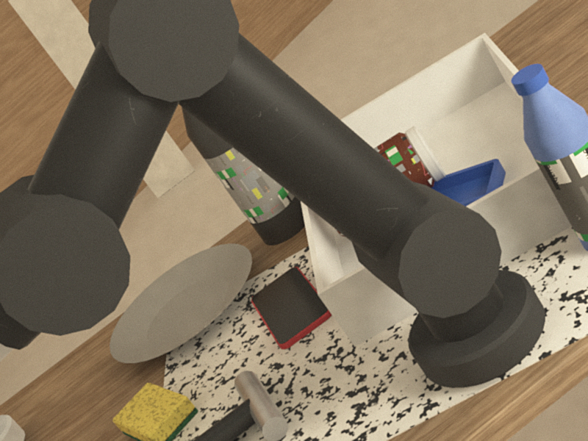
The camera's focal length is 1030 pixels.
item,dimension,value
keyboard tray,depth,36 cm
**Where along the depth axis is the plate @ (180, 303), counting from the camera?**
approx. 138.5 cm

